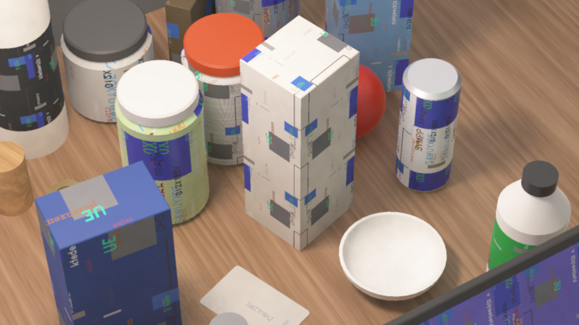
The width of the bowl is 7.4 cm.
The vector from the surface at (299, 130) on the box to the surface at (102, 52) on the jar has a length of 19.7 cm.
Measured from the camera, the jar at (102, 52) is 104.6 cm away.
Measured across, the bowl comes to 7.4 cm.
